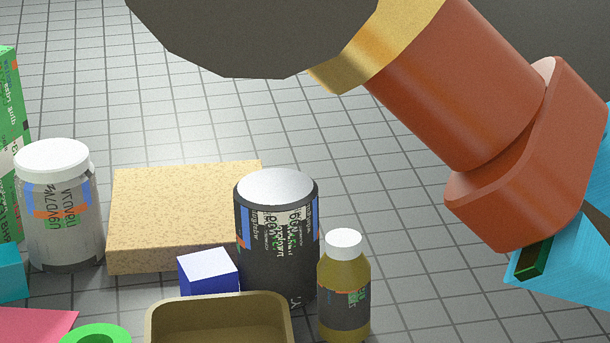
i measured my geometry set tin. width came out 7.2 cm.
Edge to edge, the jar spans 7 cm.
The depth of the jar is 97 cm.
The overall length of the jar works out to 13 cm.
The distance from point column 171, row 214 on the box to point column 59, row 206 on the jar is 12 cm.
